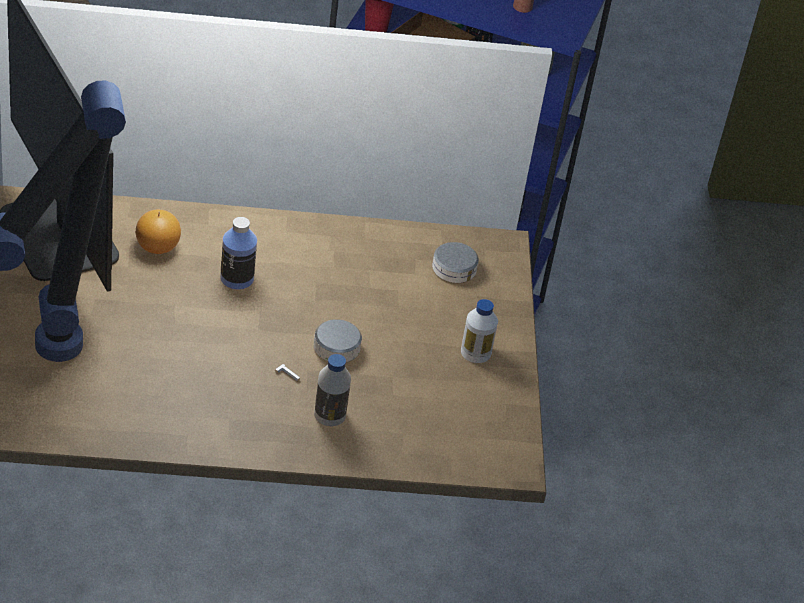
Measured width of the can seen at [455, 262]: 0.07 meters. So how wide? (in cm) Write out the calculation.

Real size = 7.0 cm (your figure)
There's nothing to calculate: the width is 7.0 cm.
